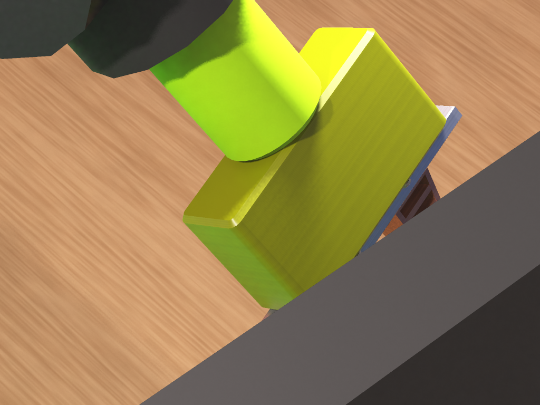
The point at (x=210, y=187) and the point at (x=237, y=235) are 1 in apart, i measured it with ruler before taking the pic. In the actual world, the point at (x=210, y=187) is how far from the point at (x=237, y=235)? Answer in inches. 1 in.
